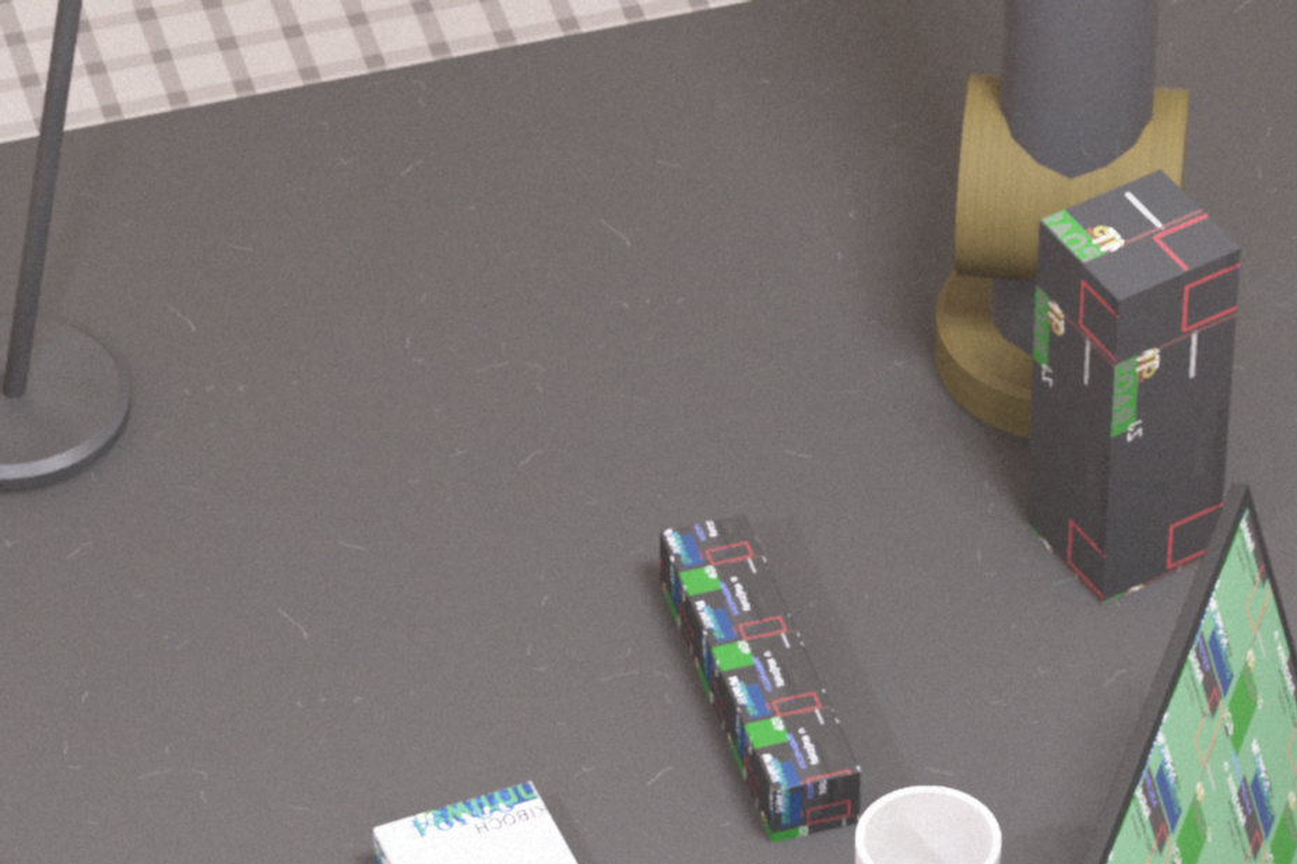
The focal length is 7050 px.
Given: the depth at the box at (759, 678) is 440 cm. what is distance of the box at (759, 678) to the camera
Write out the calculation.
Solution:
Distance from the camera = 440.0 cm (given)
Answer: 440.0 cm
